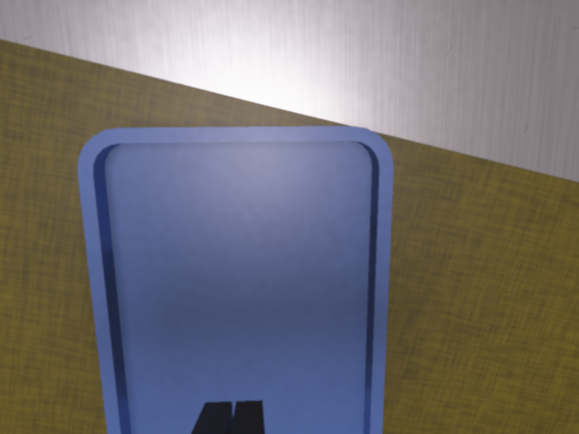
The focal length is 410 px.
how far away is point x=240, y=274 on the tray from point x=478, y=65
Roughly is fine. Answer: 5 inches
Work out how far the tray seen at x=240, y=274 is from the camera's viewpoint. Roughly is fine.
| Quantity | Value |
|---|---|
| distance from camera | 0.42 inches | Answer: 0.42 inches can't be right. It looks like about 6 inches.
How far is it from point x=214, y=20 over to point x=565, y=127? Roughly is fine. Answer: 5 inches
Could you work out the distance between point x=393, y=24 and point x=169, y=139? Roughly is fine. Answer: 4 inches
